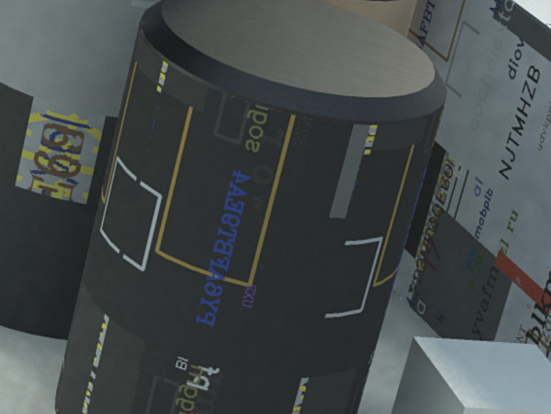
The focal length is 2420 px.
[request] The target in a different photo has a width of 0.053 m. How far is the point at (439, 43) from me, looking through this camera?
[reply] 0.701 m
